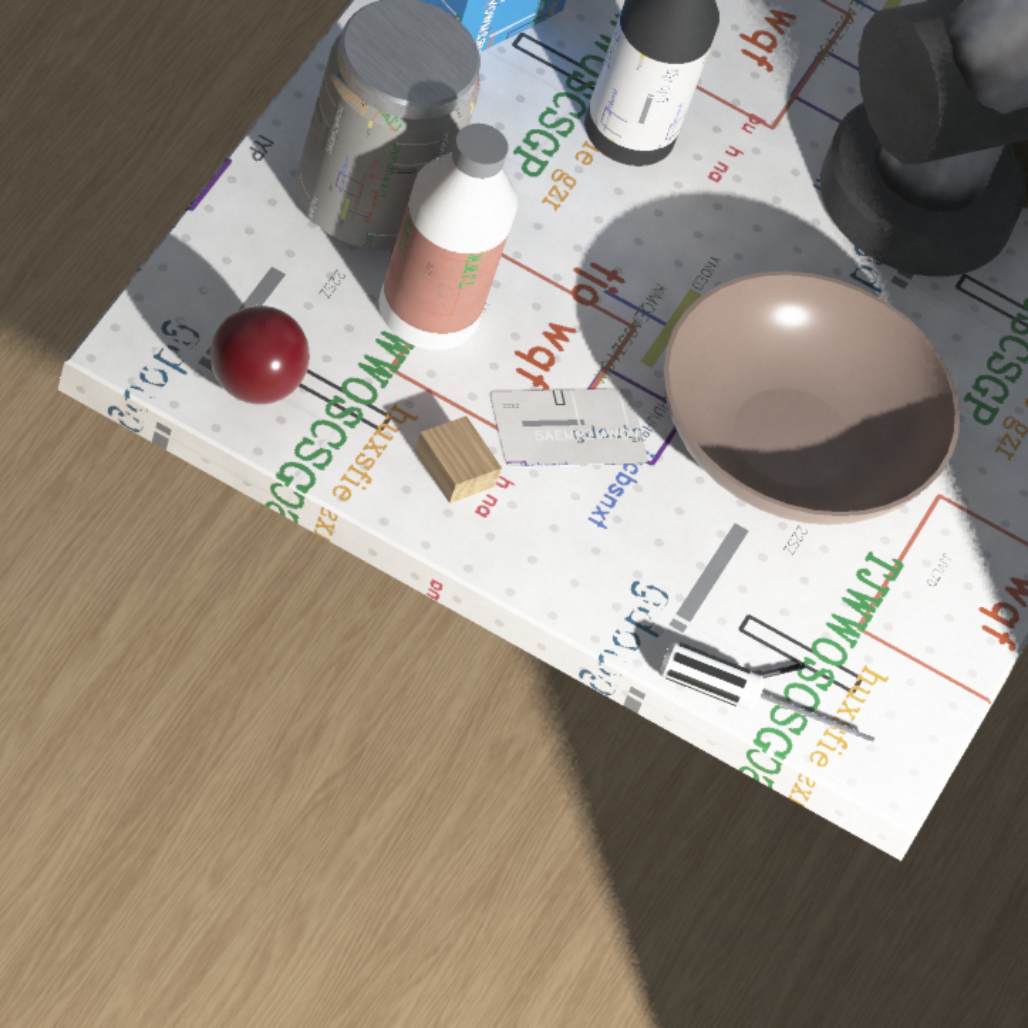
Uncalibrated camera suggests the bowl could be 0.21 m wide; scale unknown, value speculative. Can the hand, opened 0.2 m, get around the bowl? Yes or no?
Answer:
Yes
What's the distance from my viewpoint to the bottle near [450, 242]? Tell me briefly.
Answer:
The camera sees the bottle near [450, 242] at a depth of 2.9 m.
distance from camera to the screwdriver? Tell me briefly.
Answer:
The screwdriver has a depth from the camera of 2.86 m.
